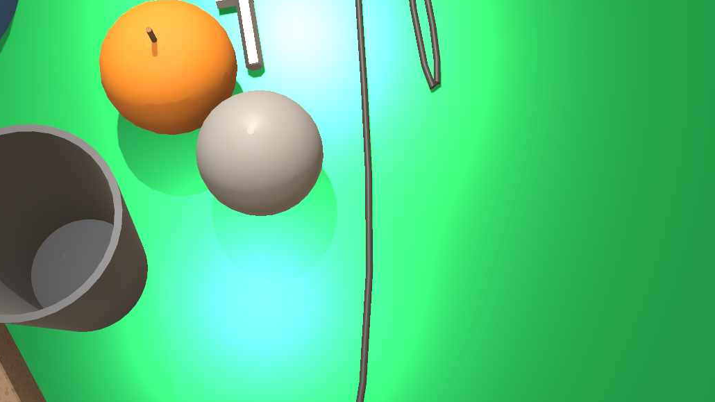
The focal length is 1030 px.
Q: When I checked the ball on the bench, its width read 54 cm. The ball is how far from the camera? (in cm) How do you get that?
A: 54 cm can't be right, so I'll go by the picture.
Real size ≈ 5.4 cm
Endpoints: (200, 172), (318, 133)
Size in the image = √((318 - 200)² + (172 - 133)²) = 124 px
Depth = focal length × real size / size in the image = 1030 × 5.4 / 124 = 44.9 cm
